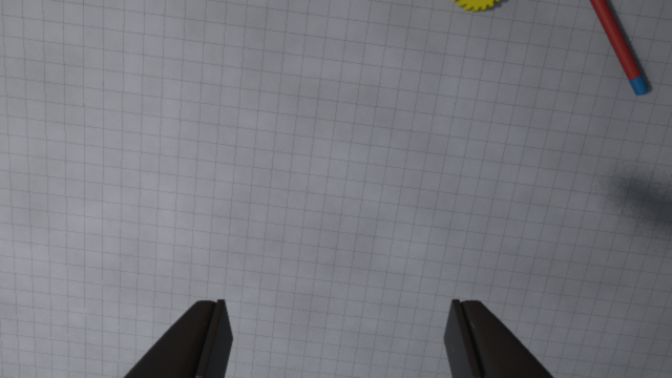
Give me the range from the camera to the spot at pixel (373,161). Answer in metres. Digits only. 0.35
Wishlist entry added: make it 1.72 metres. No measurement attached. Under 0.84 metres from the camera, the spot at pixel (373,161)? yes
